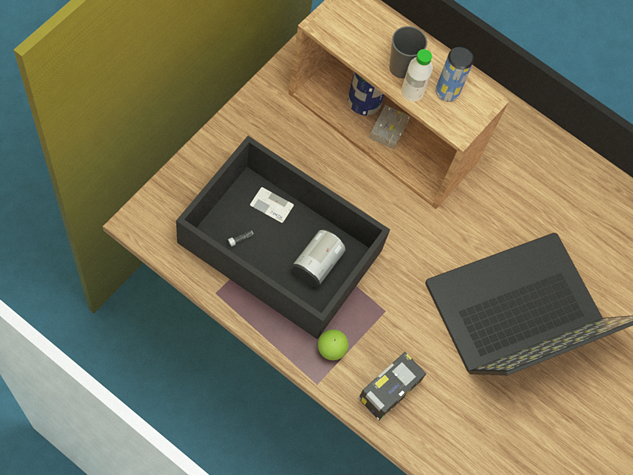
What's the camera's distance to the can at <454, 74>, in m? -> 2.13 m.
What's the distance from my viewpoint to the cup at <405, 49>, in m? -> 2.24 m.
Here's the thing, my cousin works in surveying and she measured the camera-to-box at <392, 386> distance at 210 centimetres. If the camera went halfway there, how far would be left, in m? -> 1.05 m.
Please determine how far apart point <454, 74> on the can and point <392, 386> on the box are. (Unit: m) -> 0.63 m.
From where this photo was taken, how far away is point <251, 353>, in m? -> 2.94 m.
